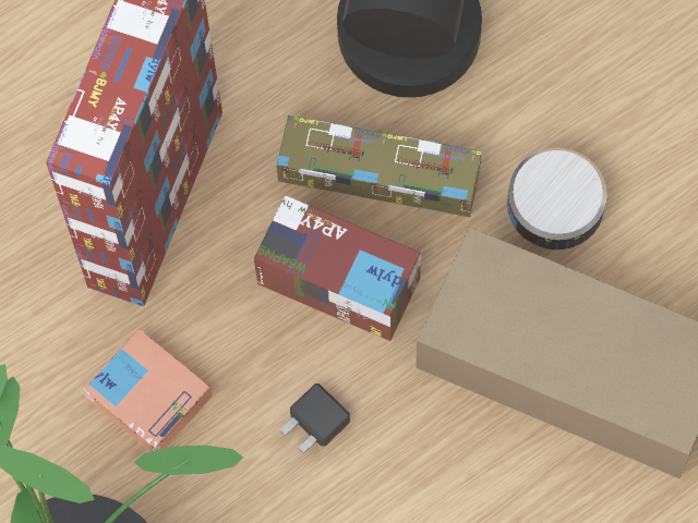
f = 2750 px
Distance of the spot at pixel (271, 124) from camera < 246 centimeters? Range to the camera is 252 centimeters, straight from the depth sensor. no
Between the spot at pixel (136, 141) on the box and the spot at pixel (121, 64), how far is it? A string stretched from the spot at pixel (136, 141) on the box to the spot at pixel (121, 64) would measure 6 centimeters.
